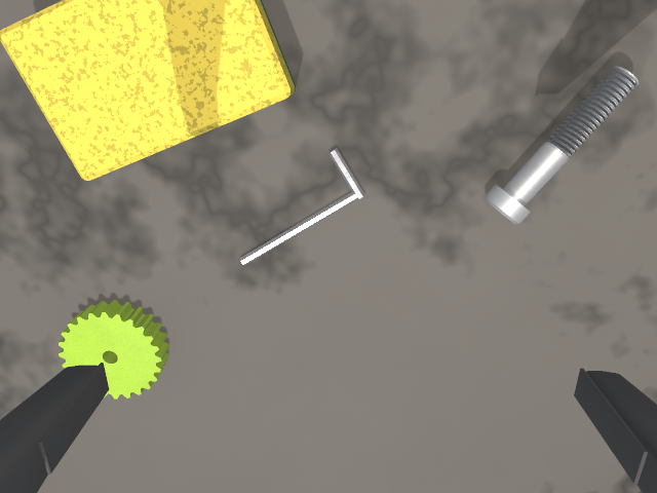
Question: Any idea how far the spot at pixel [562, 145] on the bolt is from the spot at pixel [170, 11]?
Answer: About 15.5 cm

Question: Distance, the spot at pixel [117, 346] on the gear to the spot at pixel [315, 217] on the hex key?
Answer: About 11.4 cm

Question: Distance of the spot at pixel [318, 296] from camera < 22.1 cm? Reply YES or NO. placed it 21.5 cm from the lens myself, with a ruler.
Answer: YES

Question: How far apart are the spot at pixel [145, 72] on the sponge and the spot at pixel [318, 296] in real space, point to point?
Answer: About 11.4 cm

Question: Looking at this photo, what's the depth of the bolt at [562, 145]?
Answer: About 17.8 cm

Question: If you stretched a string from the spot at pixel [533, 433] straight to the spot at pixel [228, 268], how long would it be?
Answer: About 17.5 cm

